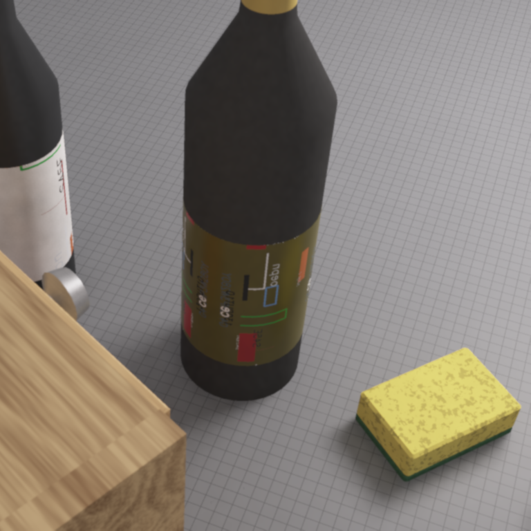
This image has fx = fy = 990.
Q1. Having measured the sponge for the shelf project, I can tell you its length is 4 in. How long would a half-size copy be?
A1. It works out to 2 in.

